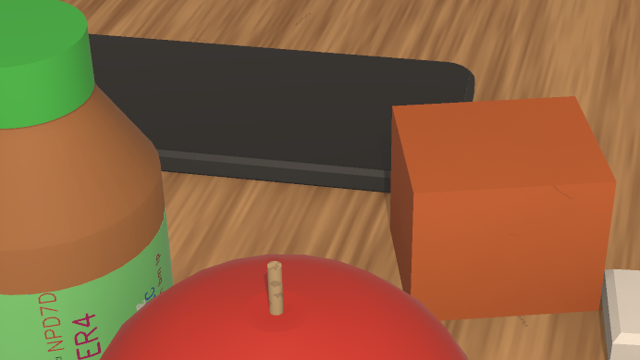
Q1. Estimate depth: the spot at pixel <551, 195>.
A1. 0.325 m.

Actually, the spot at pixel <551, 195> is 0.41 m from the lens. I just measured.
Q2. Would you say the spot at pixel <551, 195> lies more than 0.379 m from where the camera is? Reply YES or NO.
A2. YES.

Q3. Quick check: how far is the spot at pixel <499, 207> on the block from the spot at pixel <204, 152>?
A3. 0.141 m.

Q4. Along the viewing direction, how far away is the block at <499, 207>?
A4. 0.411 m.

